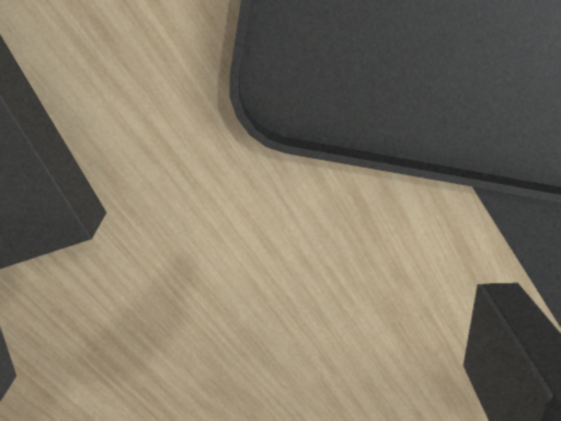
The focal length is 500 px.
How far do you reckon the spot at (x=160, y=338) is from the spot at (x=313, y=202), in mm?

roughly 150 millimetres

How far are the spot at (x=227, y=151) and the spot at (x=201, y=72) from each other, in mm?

About 46 millimetres.

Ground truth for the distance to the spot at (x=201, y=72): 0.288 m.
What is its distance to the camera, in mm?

It's 288 millimetres.

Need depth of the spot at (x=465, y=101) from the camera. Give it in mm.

The depth is 297 millimetres.

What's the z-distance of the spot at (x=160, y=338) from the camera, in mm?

That's 385 millimetres.

